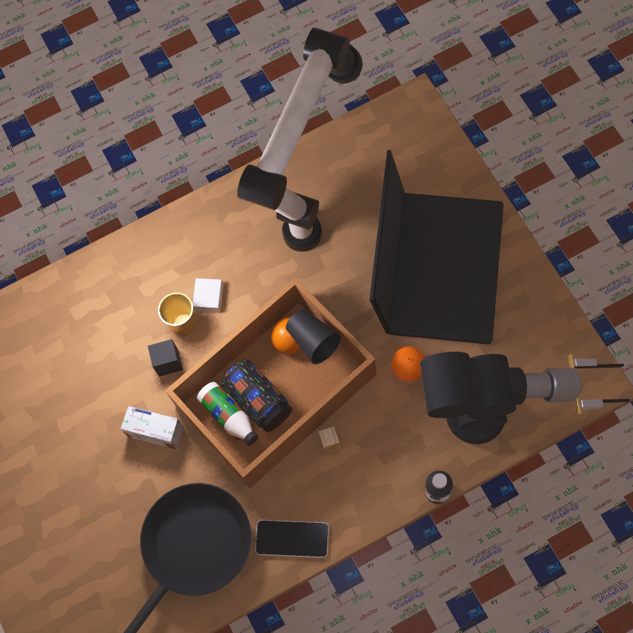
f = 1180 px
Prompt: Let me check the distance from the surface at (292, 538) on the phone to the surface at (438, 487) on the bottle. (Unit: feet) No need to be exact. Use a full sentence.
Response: As the crow flies, the surface at (292, 538) on the phone to the surface at (438, 487) on the bottle is 1 ft.

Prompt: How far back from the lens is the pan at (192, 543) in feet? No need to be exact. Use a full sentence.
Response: The camera is separated from the pan at (192, 543) by 8 ft.

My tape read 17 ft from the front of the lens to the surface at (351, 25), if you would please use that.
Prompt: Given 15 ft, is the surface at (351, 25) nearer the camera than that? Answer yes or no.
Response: no

